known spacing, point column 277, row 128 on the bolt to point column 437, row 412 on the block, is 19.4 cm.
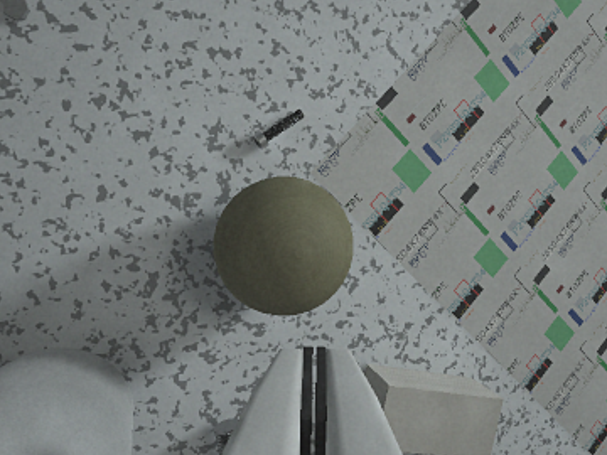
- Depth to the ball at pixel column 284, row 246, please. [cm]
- About 18.3 cm
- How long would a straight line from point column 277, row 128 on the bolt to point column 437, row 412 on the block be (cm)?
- 19.4 cm
